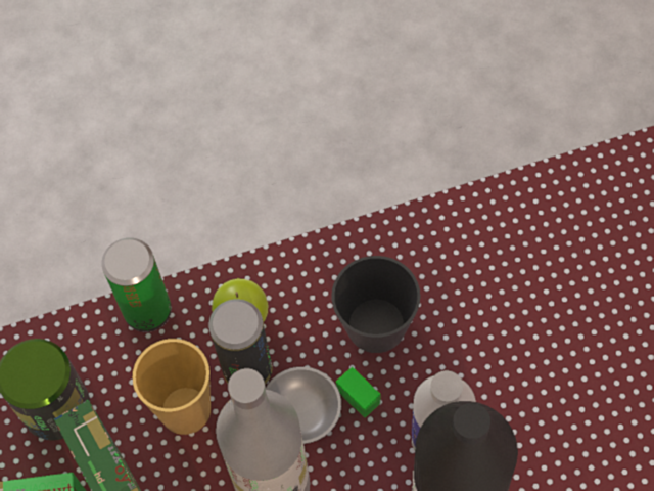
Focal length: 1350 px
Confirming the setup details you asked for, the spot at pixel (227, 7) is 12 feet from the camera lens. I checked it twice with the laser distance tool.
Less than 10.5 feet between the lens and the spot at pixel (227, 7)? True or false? false
